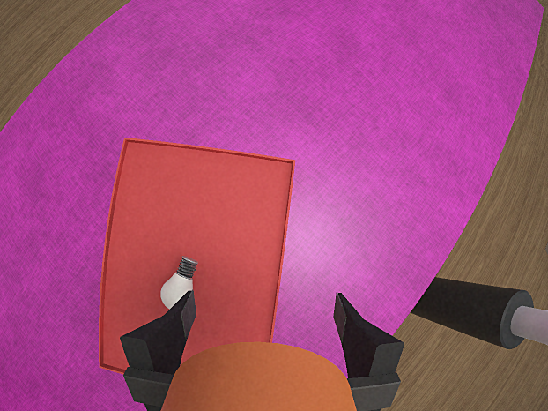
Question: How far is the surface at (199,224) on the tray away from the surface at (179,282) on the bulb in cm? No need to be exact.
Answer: 6 centimeters.

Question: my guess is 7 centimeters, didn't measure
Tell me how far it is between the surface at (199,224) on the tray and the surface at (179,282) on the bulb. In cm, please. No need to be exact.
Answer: 6 centimeters.

